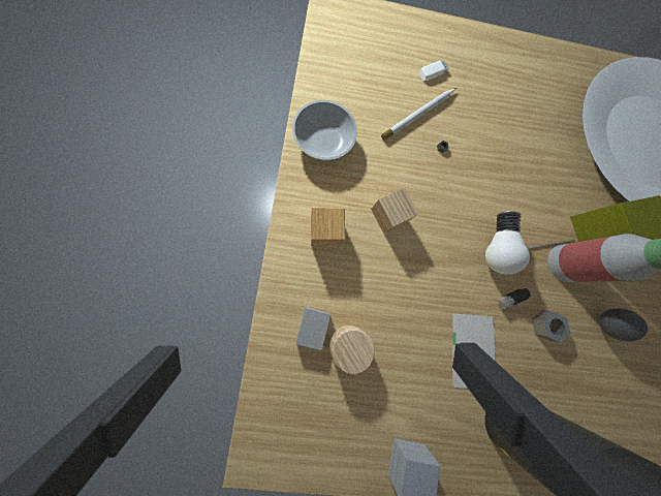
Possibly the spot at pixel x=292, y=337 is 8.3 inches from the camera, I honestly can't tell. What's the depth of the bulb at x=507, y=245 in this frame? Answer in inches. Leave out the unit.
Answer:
11.6
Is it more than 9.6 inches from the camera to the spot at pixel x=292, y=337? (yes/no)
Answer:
Yes
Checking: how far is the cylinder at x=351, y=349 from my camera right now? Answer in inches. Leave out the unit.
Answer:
10.5
